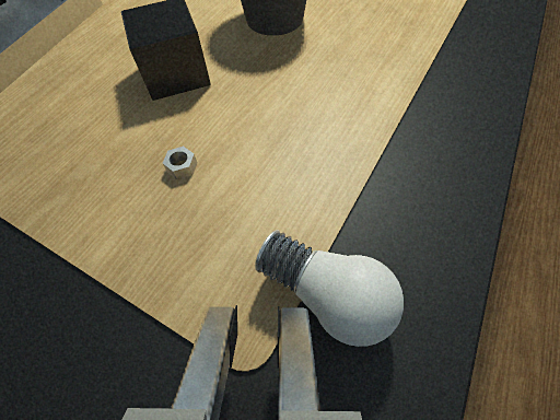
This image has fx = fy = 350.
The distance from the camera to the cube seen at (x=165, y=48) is 26 centimetres.
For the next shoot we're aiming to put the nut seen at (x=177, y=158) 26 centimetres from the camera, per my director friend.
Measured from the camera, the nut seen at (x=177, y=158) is 25 centimetres away.
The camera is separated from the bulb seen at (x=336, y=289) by 16 centimetres.
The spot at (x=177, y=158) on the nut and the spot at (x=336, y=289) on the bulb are 15 centimetres apart.
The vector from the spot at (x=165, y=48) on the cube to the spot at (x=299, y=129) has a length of 11 centimetres.
